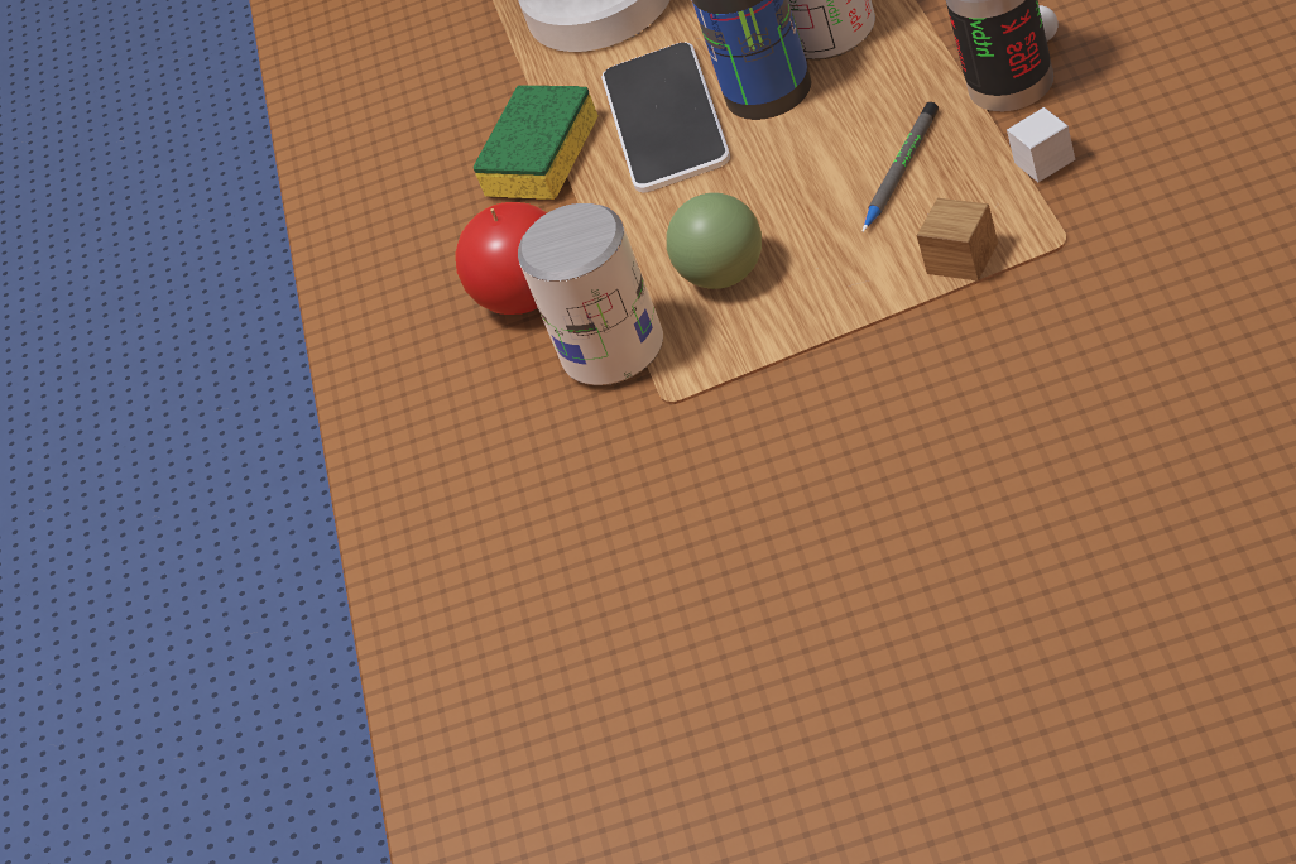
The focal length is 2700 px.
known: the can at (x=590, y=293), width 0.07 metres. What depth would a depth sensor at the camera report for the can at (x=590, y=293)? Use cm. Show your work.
Actual size = 7.0 cm (from the question)
Endpoints: (541, 313), (640, 275)
Size in pixels = √((640 - 541)² + (313 - 275)²) = 106 px
Depth = focal length × actual size / size in pixels = 2700 × 7.0 / 106 = 178.3 cm
